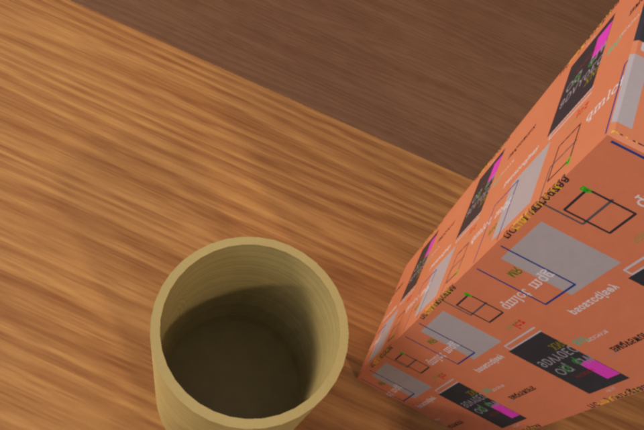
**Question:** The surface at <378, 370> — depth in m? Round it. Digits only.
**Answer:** 0.28

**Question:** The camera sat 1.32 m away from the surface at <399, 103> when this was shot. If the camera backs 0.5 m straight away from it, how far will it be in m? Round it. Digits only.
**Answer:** 1.82

